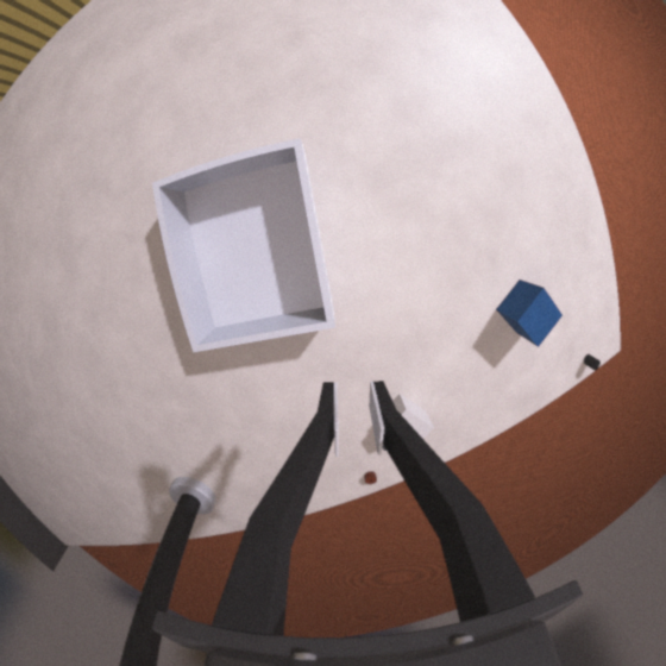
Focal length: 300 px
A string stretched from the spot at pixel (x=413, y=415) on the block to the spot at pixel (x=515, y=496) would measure 2174 mm.
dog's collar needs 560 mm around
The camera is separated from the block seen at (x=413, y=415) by 367 mm.
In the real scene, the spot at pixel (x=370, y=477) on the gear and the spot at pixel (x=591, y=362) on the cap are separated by 420 mm, point to point.
